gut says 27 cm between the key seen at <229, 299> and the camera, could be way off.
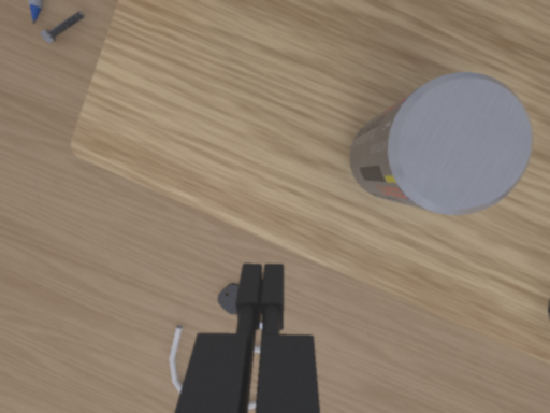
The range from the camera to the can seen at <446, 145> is 15 cm.
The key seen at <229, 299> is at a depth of 28 cm.
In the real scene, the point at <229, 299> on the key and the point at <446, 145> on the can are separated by 22 cm, point to point.
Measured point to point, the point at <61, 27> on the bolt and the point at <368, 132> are 28 cm apart.
